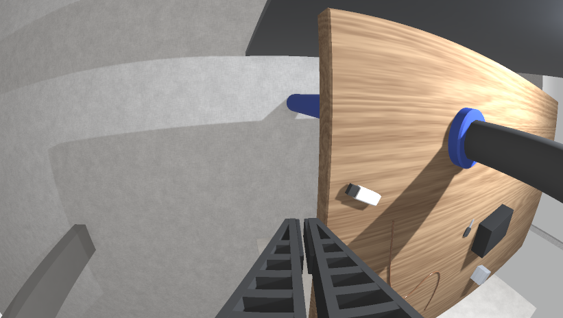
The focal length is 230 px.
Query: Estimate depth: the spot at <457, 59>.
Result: 23.2 cm
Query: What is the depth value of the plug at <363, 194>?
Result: 23.6 cm
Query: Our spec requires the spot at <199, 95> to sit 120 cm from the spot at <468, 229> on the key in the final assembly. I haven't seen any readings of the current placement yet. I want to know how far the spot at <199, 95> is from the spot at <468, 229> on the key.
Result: 112.8 cm
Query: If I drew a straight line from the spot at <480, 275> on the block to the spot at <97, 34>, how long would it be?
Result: 184.4 cm
